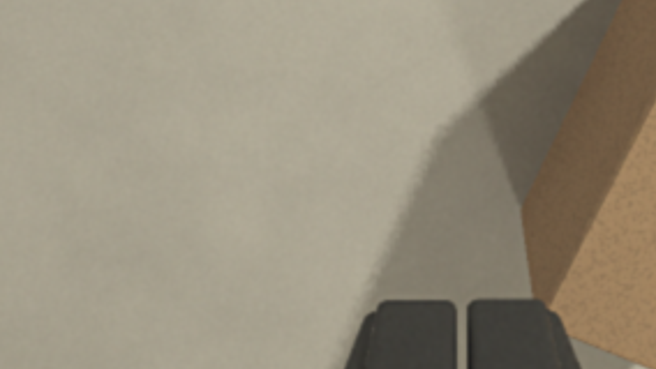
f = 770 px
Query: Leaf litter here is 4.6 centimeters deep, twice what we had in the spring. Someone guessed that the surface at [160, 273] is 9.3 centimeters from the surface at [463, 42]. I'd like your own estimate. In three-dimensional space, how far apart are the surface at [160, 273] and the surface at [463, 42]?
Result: 11.6 centimeters.
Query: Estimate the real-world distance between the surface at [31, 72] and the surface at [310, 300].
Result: 10.4 centimeters.
